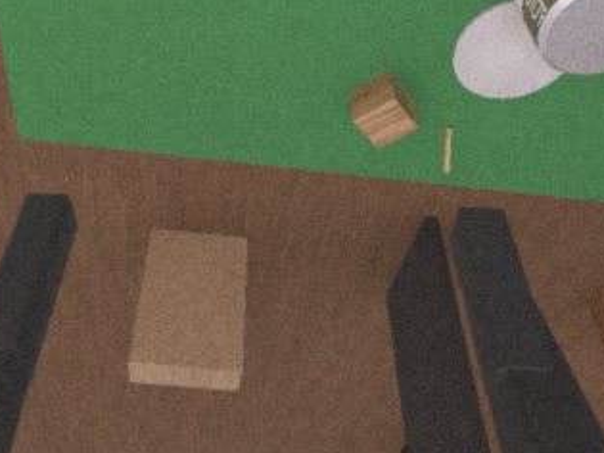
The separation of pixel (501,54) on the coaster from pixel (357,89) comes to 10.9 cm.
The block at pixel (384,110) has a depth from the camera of 48.4 cm.
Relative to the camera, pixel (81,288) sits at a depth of 209.2 cm.
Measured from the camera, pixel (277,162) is 57.6 cm away.
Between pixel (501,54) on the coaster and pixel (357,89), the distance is 10.9 cm.
